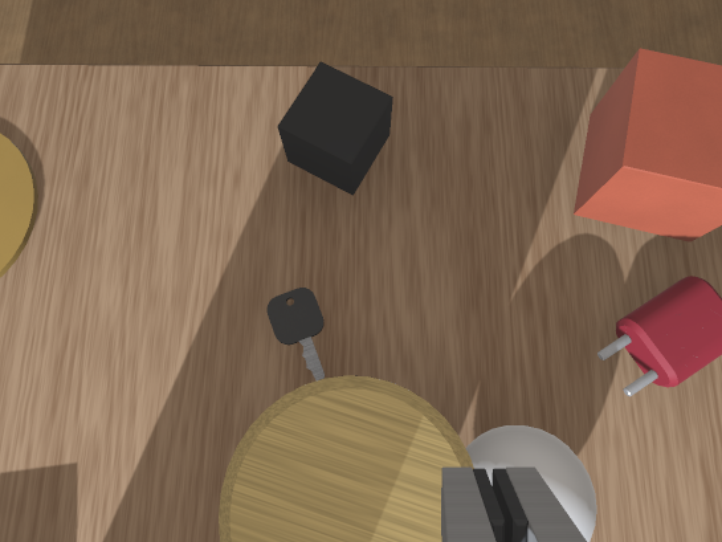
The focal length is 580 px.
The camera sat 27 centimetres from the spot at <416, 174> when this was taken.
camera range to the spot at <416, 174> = 27 centimetres
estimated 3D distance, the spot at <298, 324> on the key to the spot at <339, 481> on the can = 11 centimetres
